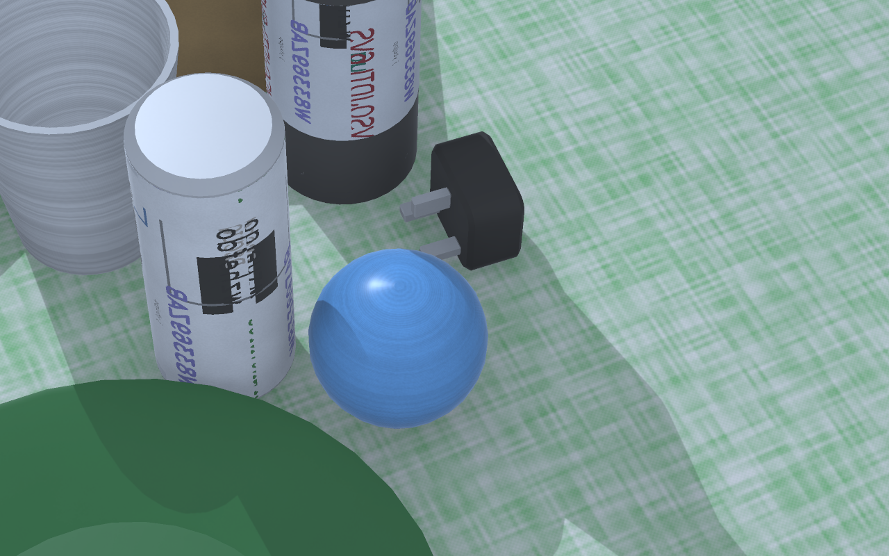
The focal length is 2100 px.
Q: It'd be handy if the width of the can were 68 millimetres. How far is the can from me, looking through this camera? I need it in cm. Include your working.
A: Physical span ≈ 5.2 cm
Edges: (138, 240), (289, 232)
Apparent span = √((289 − 138)² + (240 − 232)²) = 151 px
Depth = focal length × physical span / apparent span = 2100 × 5.2 / 151 = 72.3 cm
